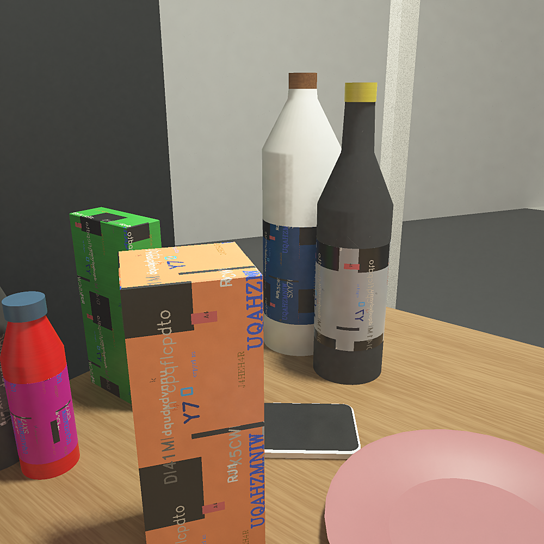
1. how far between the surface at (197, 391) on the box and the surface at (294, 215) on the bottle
31 cm.
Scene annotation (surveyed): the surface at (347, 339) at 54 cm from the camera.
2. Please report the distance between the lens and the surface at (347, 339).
54 cm.
